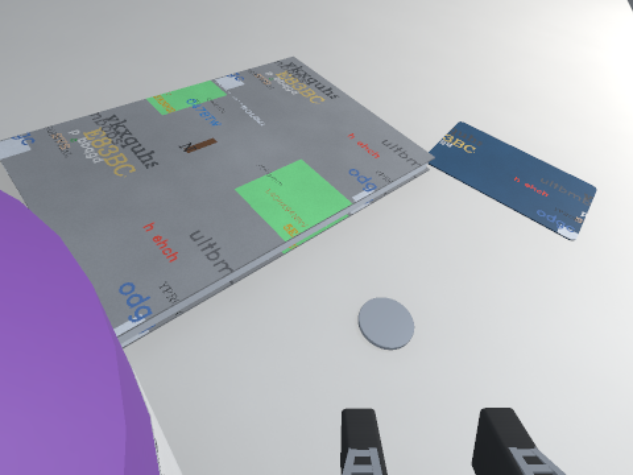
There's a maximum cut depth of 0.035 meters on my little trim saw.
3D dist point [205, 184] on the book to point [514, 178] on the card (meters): 0.166
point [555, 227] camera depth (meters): 0.212
